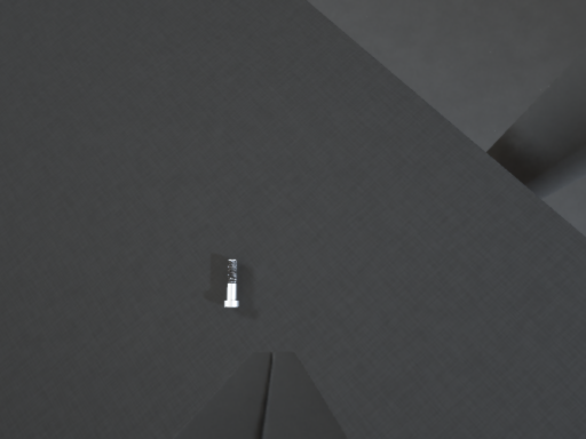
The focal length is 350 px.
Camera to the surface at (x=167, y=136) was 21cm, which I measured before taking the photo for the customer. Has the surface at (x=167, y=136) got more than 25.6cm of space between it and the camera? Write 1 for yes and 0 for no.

0

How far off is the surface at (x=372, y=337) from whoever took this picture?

about 16.9cm

